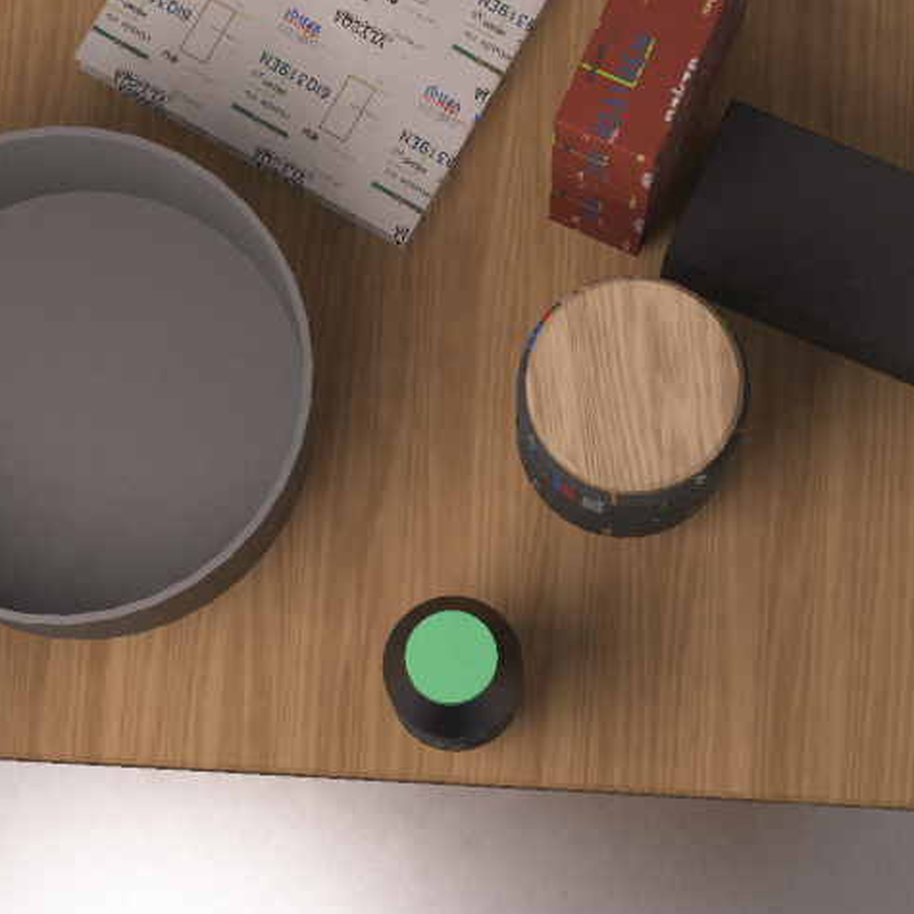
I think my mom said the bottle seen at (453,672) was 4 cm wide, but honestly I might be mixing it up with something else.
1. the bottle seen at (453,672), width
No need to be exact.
My estimate is 5 cm.
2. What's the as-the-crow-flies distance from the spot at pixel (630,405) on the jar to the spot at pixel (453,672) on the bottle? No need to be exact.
~11 cm
